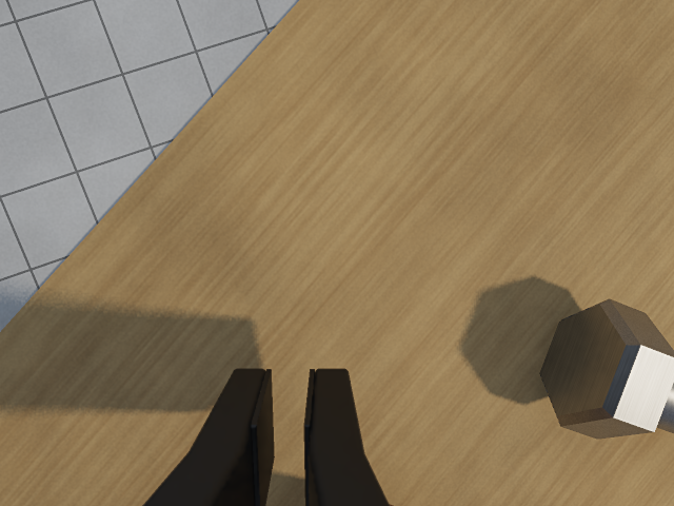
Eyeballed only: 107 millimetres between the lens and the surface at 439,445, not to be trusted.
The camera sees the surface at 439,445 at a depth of 143 millimetres.
